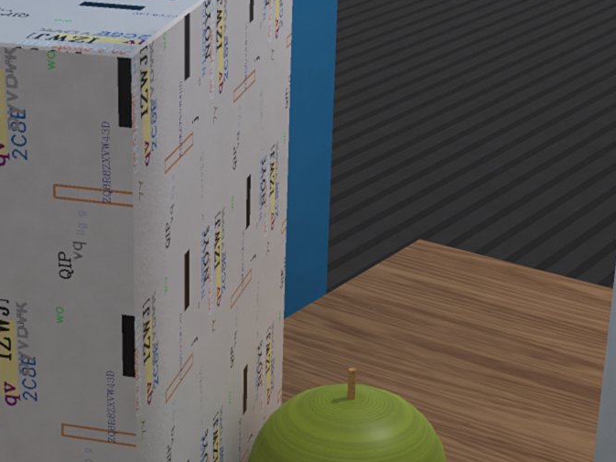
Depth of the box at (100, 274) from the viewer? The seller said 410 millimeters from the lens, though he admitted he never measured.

Roughly 390 millimeters from the viewpoint.

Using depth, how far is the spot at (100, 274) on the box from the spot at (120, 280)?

I get 5 millimeters.

